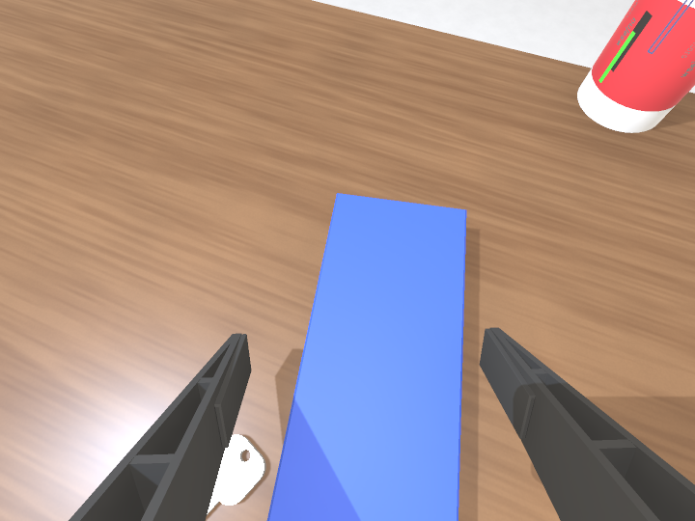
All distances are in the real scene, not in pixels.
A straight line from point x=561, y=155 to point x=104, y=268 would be 23.7 cm long.
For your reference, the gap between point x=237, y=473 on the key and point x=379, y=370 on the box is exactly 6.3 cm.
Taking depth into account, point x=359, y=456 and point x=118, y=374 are 10.4 cm apart.
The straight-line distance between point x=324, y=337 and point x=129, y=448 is 8.5 cm.
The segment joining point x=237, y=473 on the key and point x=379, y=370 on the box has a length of 6.3 cm.
